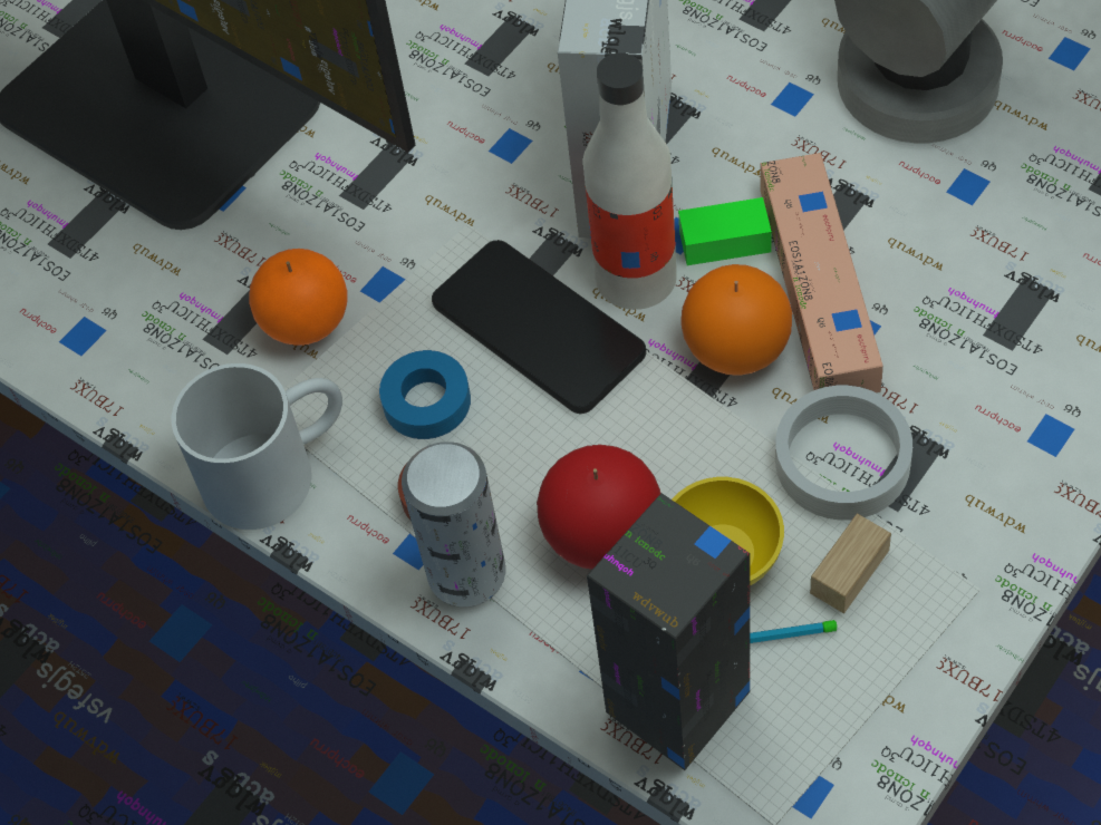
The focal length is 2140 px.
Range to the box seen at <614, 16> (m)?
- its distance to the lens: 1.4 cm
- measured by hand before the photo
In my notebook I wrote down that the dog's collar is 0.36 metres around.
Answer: That 1.4 cm doesn't fit this picture. I'd estimate 1.43 metres.
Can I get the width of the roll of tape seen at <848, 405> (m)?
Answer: 0.09 metres
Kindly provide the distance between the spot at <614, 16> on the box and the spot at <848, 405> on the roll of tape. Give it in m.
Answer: 0.31 metres
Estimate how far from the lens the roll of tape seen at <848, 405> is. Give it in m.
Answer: 1.48 metres
